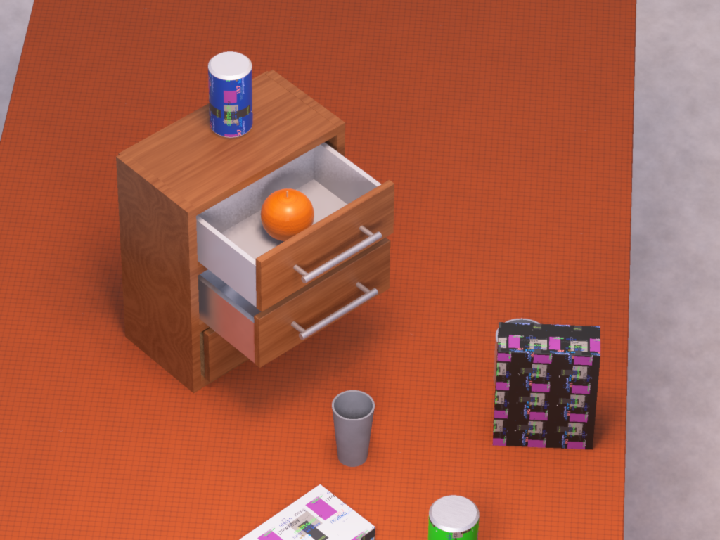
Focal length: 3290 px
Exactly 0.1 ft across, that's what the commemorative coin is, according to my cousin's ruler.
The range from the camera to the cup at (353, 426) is 16.3 ft.
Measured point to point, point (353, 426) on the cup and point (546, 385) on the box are 1 ft apart.
